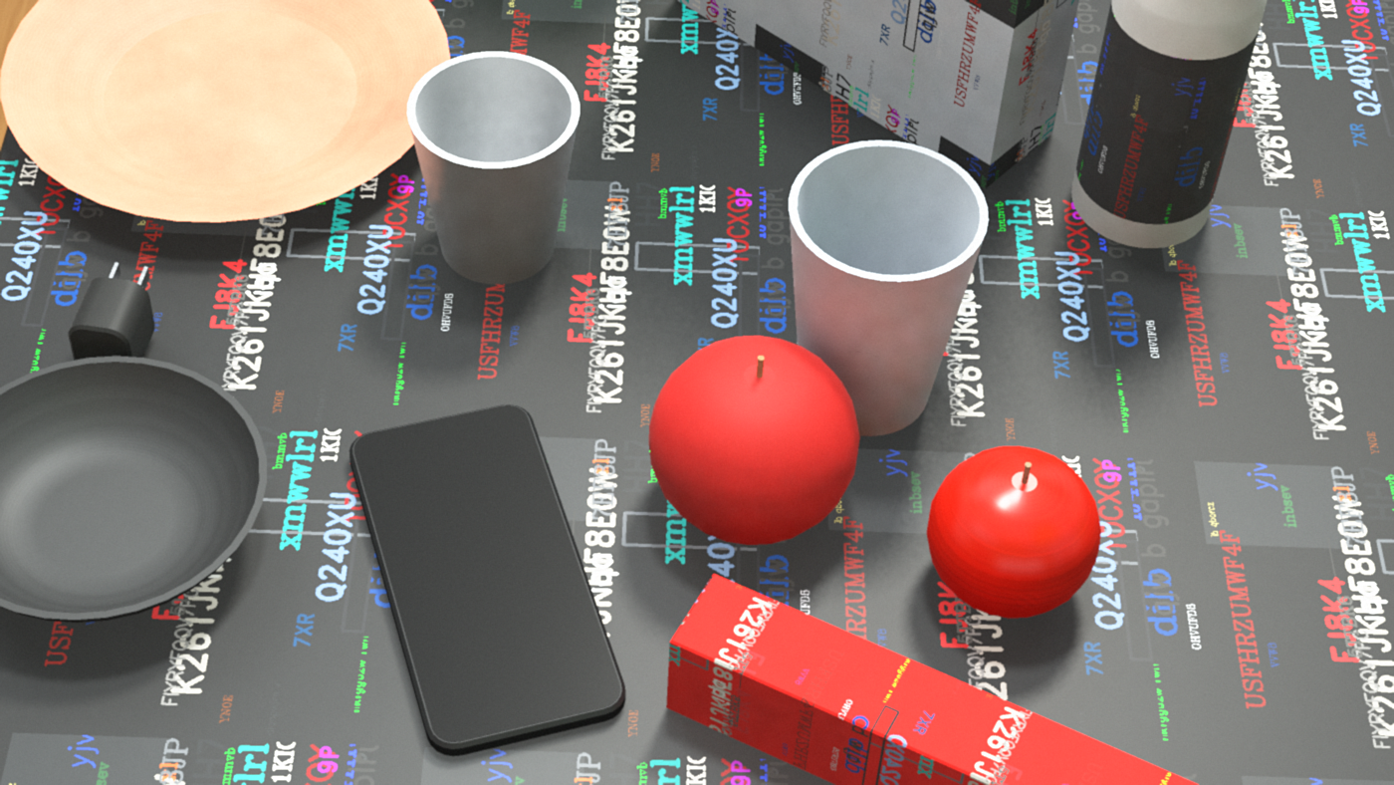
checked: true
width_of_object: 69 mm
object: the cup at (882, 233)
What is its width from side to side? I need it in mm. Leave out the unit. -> 69
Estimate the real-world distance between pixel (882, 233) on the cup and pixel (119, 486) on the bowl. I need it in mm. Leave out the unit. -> 324
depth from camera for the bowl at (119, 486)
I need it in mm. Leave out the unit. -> 980
